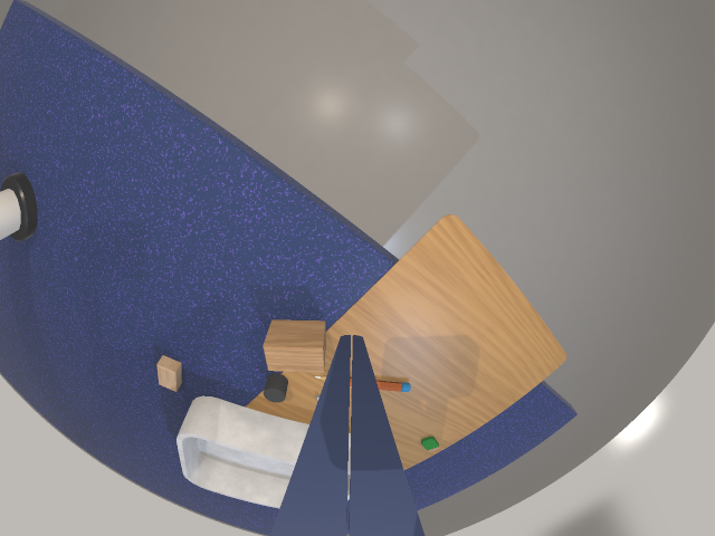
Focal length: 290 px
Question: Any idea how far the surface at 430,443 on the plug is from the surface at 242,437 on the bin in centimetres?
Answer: 26.3

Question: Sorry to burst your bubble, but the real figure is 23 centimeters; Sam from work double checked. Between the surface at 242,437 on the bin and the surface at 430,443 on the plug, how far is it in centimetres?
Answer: 23

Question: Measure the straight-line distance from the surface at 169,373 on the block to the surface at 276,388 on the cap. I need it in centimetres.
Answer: 11.8

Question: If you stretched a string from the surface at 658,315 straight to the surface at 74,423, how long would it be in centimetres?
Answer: 287.6

